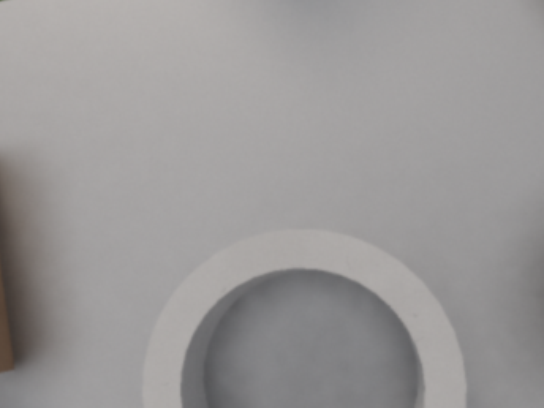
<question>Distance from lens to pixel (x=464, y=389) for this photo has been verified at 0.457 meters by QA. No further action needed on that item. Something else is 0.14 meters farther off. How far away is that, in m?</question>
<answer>0.597 meters</answer>
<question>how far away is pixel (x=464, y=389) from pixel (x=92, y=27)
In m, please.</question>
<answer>approx. 0.259 meters</answer>
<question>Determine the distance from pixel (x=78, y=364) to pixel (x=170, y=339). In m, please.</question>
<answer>approx. 0.091 meters</answer>
